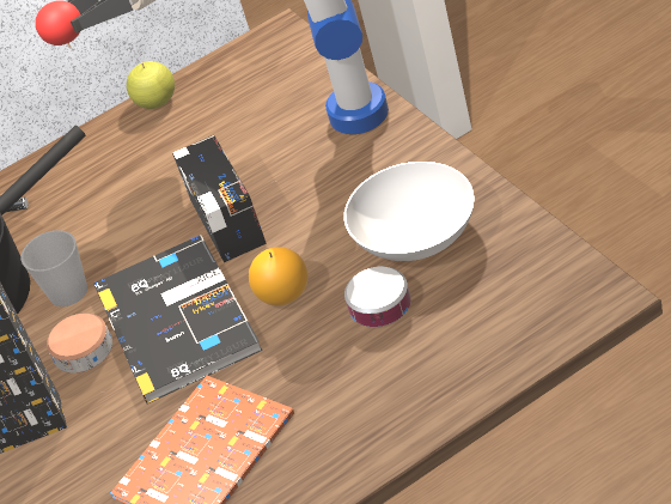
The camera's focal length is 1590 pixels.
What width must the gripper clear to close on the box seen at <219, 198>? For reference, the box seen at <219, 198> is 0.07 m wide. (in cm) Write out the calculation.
True size ≈ 7.0 cm, as given
So the width is 7.0 cm.
